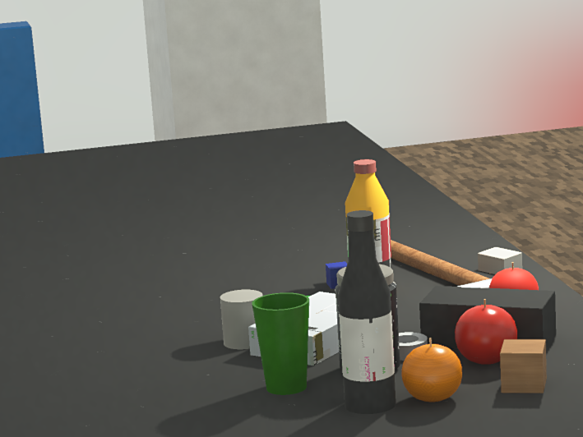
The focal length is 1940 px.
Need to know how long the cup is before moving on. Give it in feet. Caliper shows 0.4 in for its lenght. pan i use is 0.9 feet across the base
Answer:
It looks closer to 0.4 feet, so I'd double-check that 0.4 in.
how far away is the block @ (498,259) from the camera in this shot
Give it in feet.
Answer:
8.9 feet
